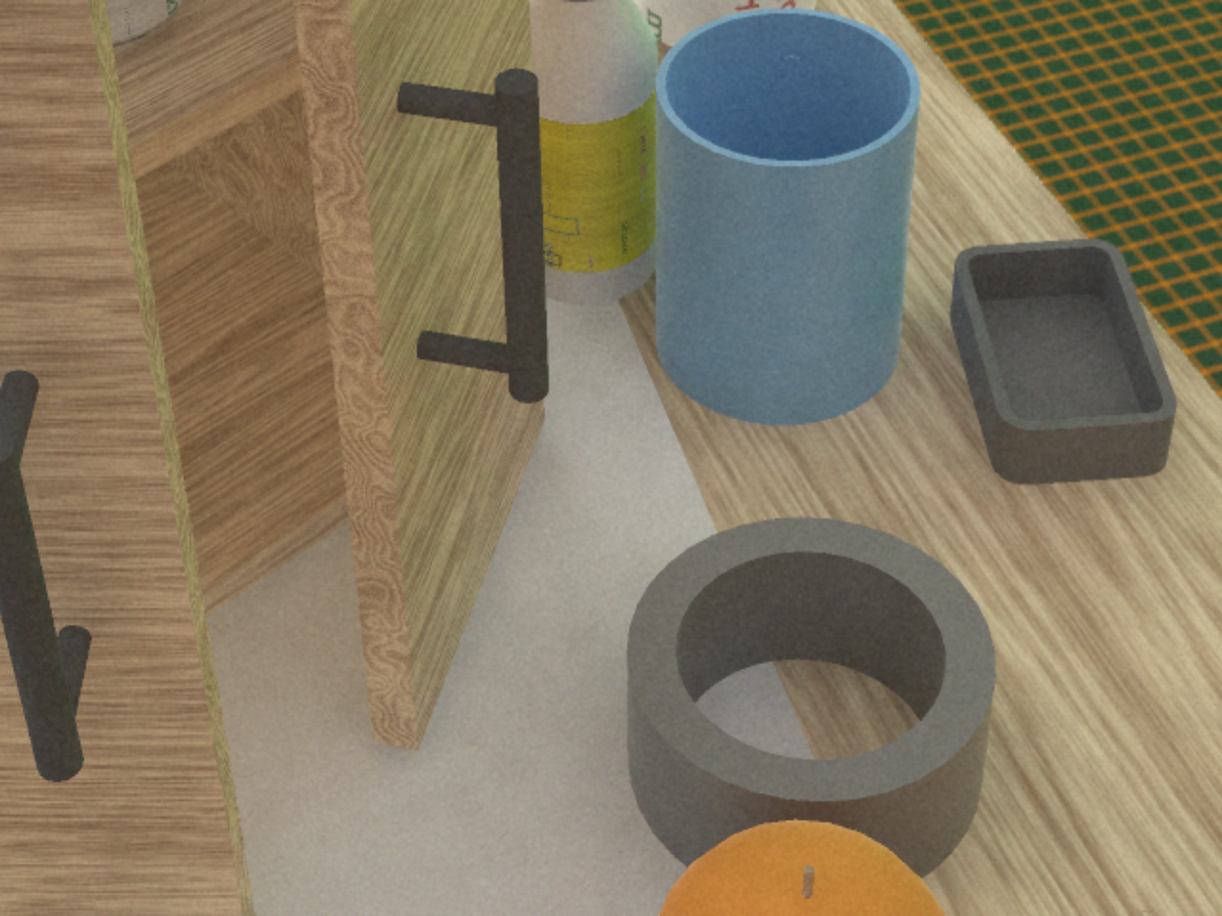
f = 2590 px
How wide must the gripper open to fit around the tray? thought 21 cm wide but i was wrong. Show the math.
Depth ~ 86.4 cm
Edges: (971, 387), (1151, 335)
Apparent size = sqrt((1151 - 971)**2 + (387 - 335)**2) = 187 px
Physical size = depth * apparent size / focal length = 86.4 * 187 / 2590 = 6.2 cm
